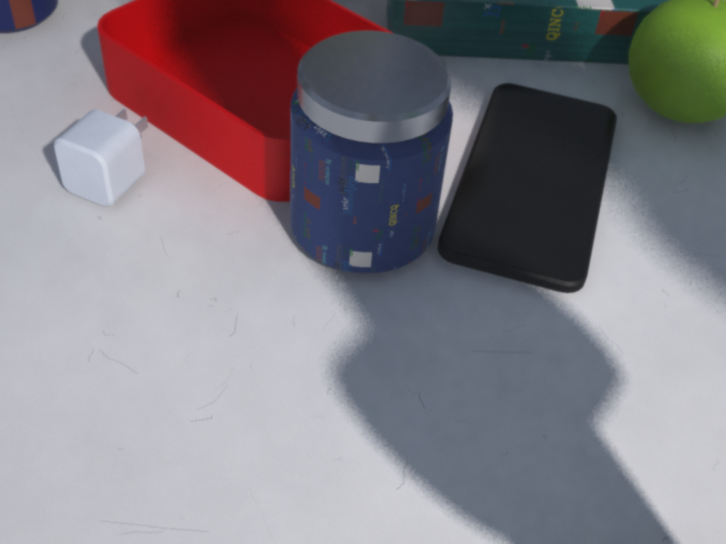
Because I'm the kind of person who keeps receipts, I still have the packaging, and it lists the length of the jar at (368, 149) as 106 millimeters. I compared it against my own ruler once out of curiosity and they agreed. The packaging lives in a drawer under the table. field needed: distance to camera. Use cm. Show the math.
Real size = 10.6 cm (your figure)
Edge pixels: (371, 30), (371, 273)
Apparent size = 273 - 30 = 243 px
Focal length ≈ 920 px
Depth = focal length · real size / apparent size = 920 · 10.6 / 243 = 40.1 cm
